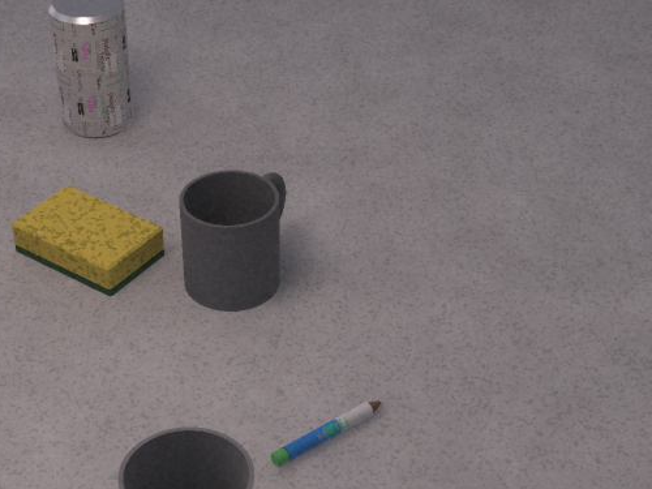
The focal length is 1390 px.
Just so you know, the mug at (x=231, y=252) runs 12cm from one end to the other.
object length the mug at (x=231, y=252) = 12cm
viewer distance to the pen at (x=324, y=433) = 104.6cm
